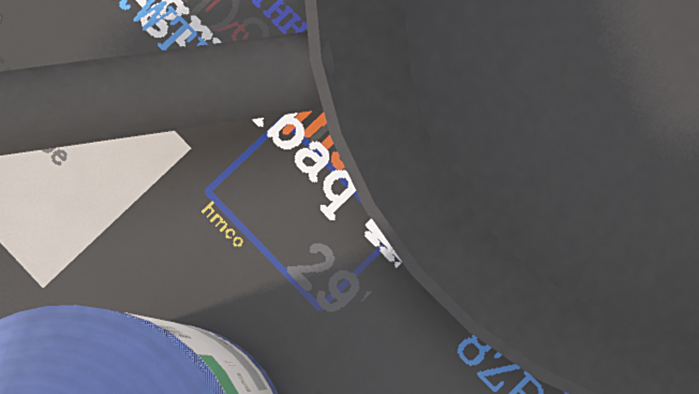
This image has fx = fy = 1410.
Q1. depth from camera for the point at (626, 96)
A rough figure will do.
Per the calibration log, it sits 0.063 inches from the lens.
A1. About 16 inches, going by the photo. Is 0.063 inches a typo?

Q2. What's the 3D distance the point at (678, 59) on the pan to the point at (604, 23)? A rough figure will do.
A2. 1 inch.

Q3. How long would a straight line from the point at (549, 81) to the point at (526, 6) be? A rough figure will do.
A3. 1 inch.

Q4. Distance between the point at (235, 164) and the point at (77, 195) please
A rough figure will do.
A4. 2 inches.

